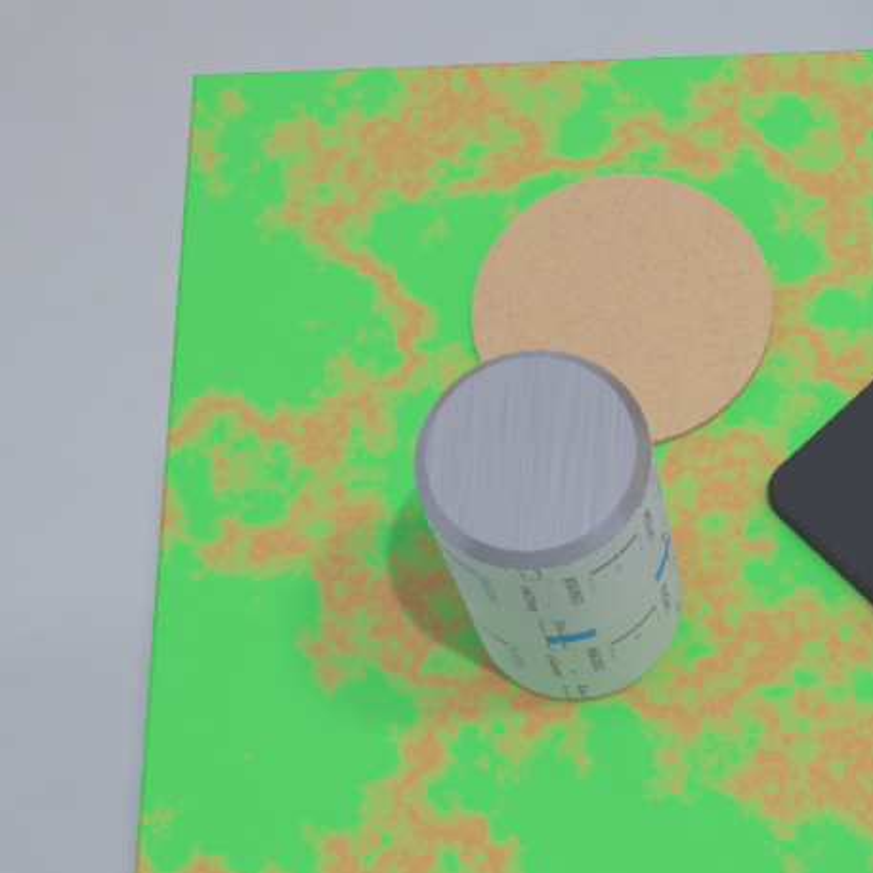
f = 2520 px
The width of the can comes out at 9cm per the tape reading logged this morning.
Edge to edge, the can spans 9cm.
